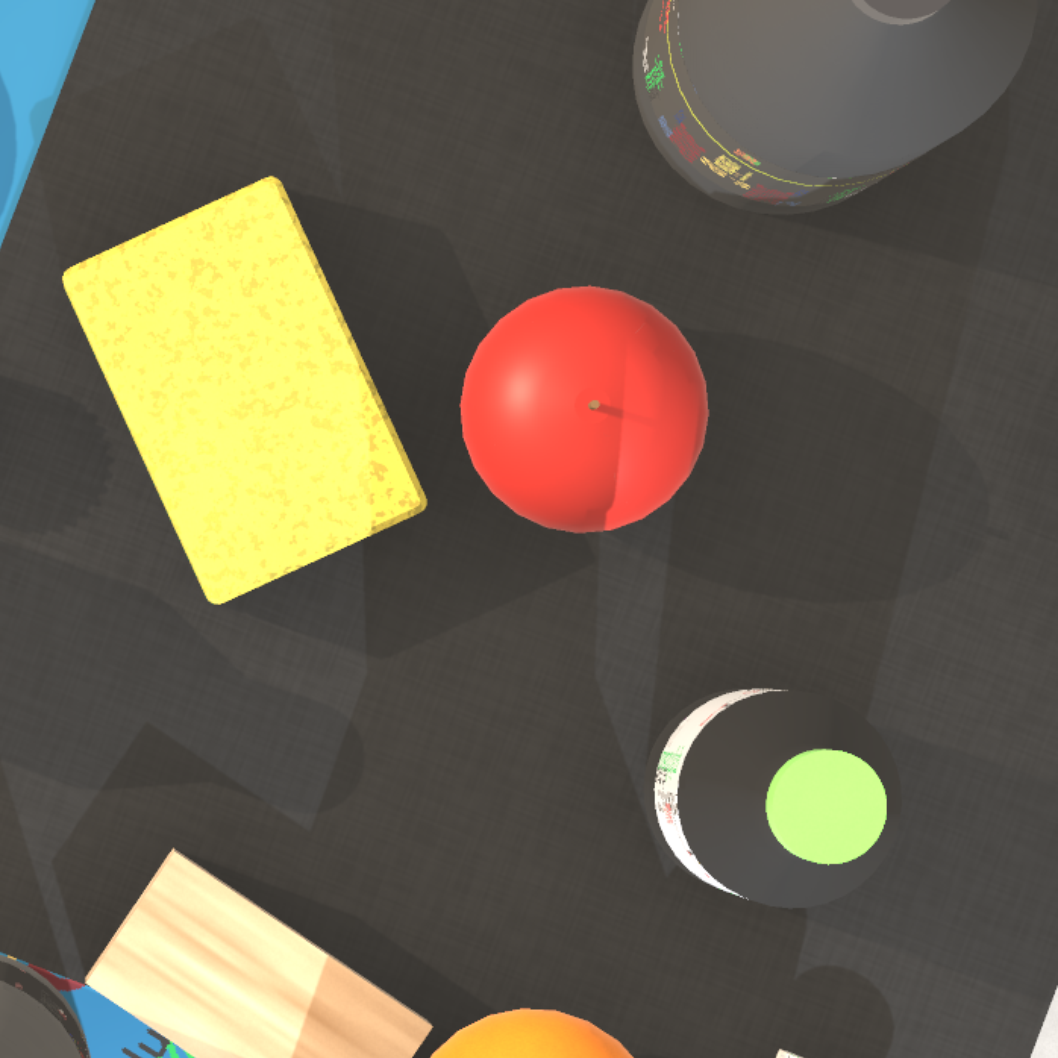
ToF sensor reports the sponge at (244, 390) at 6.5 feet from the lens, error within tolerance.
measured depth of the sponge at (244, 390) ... 6.5 feet
